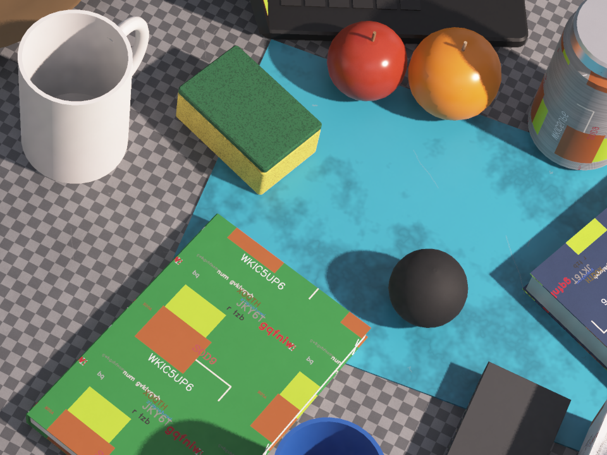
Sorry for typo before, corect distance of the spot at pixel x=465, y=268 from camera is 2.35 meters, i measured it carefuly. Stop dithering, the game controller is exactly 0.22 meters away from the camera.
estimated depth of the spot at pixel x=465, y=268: 2.35 meters
